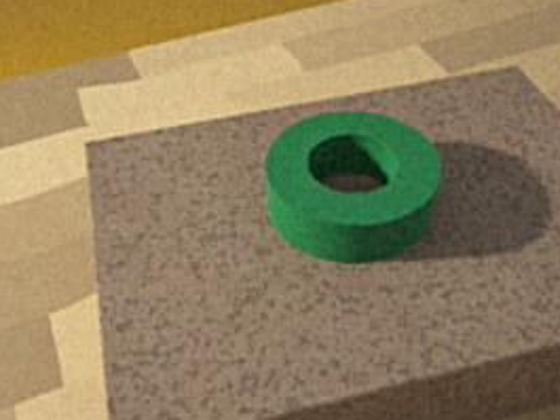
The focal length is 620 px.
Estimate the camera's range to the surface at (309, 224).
20.4 centimeters
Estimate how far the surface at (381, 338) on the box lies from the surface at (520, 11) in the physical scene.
31.9 centimeters
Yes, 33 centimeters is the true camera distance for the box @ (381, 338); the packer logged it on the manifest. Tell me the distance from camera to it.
33 centimeters
